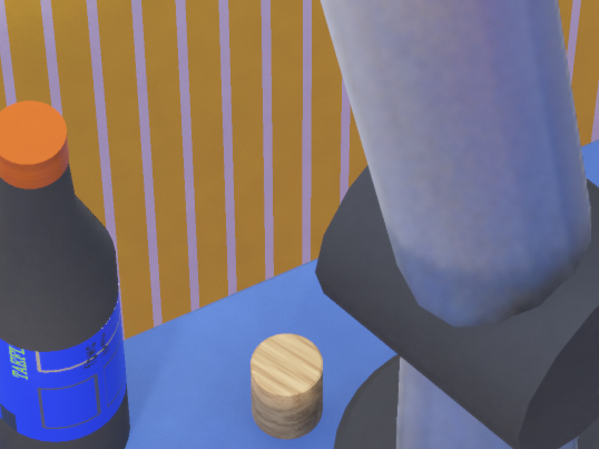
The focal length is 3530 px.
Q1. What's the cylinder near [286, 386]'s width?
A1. 0.03 metres.

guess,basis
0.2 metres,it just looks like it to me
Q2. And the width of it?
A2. 0.03 metres.

